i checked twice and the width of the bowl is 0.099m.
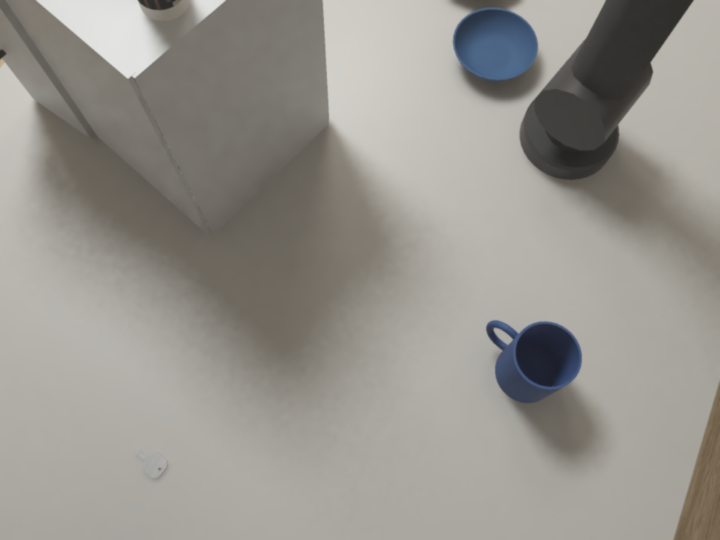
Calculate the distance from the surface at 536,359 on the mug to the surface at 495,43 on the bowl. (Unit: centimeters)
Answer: 38.9 cm
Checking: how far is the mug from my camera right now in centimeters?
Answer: 73.8 cm
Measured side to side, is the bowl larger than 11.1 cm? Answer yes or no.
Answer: no
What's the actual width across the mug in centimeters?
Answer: 8.6 cm
